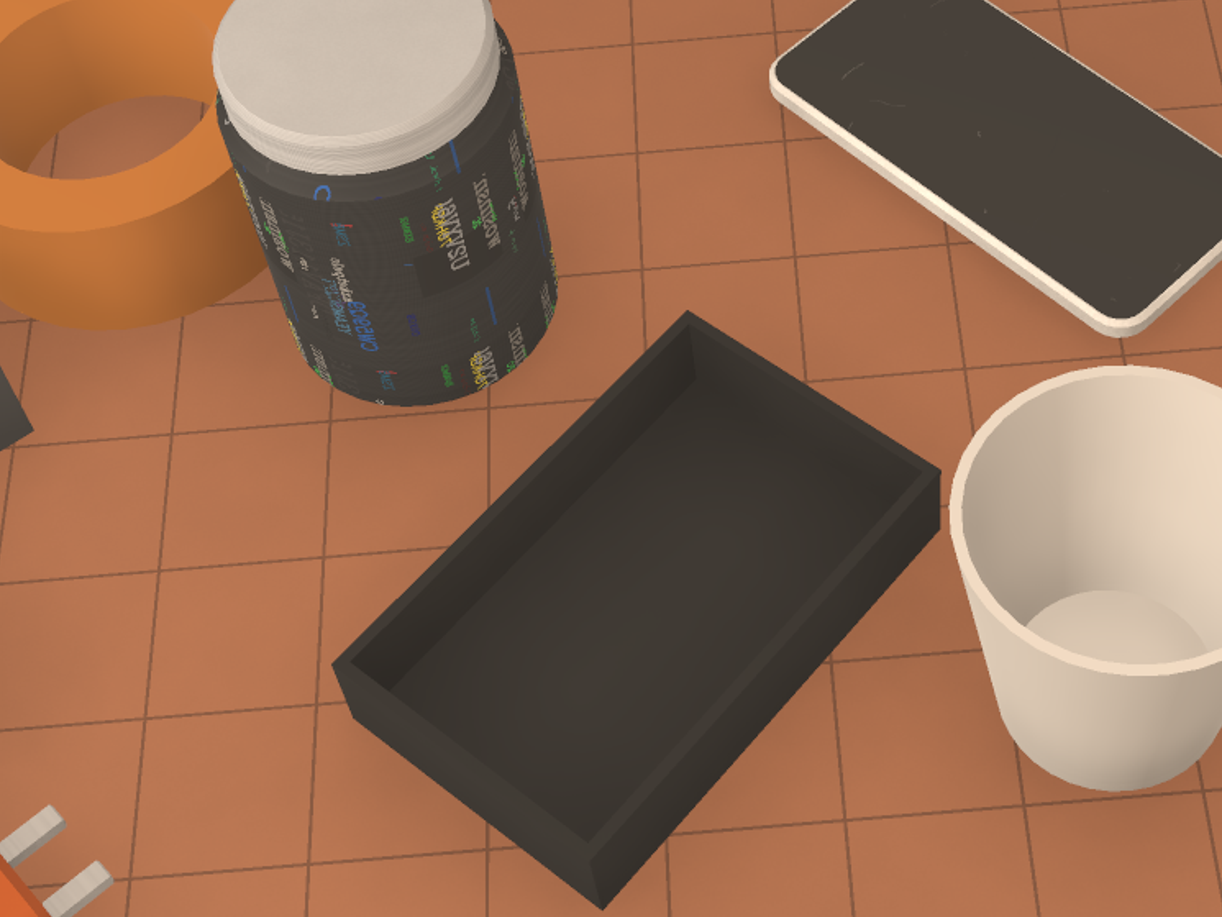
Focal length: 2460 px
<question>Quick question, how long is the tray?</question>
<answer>About 0.148m</answer>
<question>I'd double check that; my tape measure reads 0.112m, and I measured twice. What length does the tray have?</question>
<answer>0.112m</answer>
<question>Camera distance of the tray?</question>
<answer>About 0.515m</answer>
